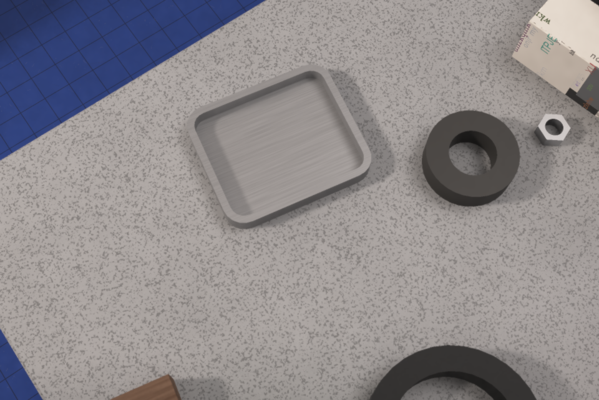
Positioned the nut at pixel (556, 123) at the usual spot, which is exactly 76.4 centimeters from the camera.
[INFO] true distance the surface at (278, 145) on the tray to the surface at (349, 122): 6.7 centimeters
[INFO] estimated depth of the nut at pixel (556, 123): 76.4 centimeters
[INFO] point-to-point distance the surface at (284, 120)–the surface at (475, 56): 19.5 centimeters
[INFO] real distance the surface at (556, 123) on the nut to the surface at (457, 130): 9.9 centimeters
